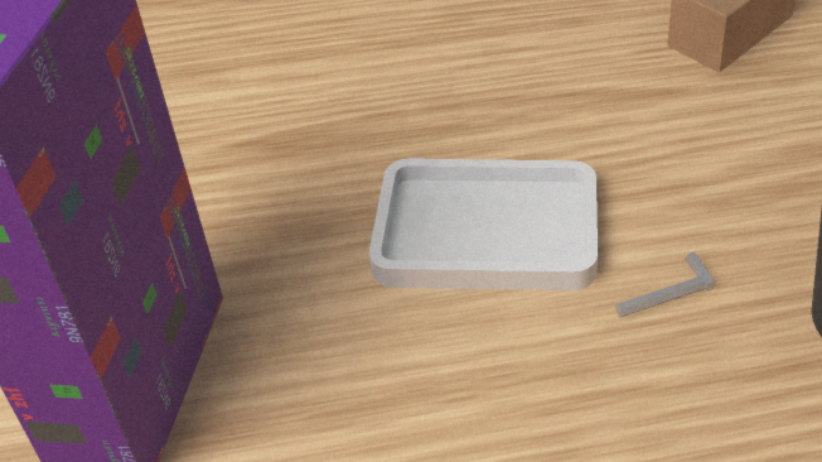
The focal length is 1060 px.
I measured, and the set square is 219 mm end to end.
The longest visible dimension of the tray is 102 mm.
